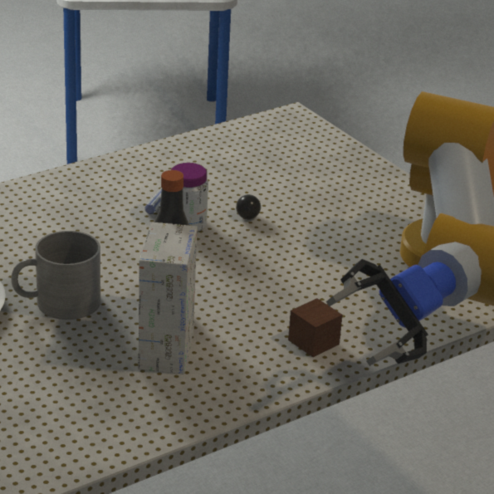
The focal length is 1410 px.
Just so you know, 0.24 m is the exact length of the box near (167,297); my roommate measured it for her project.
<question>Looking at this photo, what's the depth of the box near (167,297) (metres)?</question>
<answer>Approximately 2.2 m.</answer>
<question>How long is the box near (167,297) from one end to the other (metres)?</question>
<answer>0.24 m.</answer>
